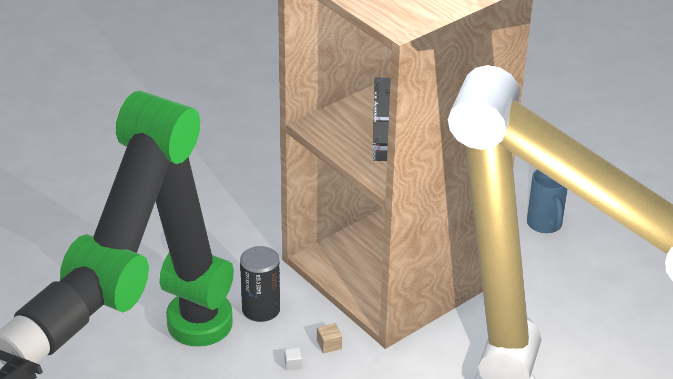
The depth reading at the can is 2.35 metres.
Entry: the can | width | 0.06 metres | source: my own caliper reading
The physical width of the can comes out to 0.06 metres.
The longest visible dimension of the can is 0.12 metres.
